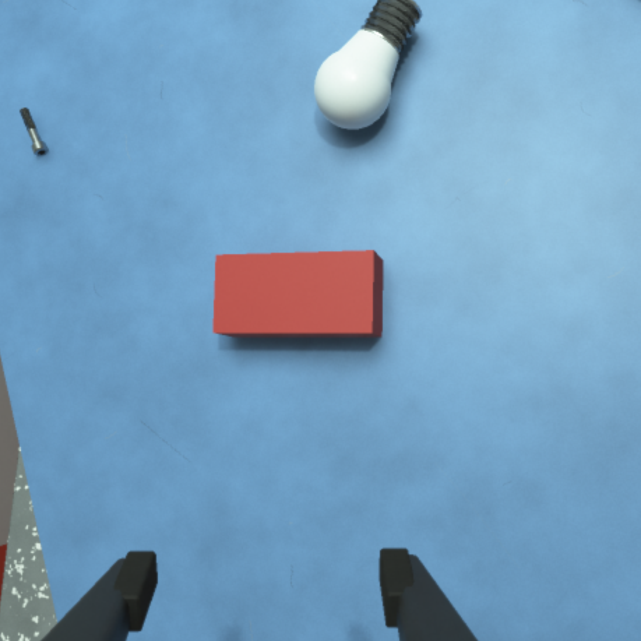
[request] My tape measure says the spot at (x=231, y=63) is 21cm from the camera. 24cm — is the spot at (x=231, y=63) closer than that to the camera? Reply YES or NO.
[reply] YES
